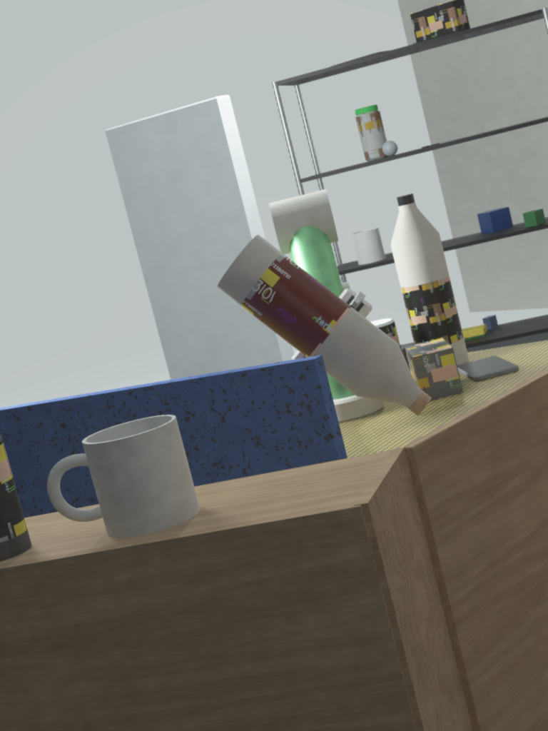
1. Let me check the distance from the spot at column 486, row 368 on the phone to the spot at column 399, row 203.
around 34.9 cm
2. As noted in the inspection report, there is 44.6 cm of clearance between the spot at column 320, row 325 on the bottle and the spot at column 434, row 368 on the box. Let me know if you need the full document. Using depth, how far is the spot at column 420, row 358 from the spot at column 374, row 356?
around 40.9 cm
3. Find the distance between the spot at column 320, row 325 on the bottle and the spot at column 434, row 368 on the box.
44.6 cm
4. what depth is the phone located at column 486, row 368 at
around 228.5 cm
